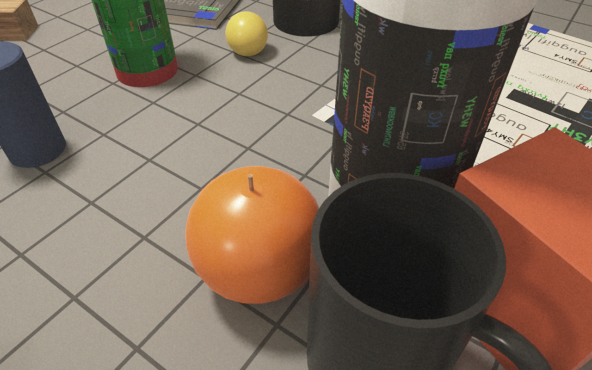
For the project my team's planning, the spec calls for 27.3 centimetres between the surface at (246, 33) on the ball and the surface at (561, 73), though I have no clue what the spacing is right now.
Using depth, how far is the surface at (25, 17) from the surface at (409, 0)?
47.1 centimetres
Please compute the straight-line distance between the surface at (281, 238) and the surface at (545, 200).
12.3 centimetres
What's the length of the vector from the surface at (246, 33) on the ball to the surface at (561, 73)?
31.1 centimetres
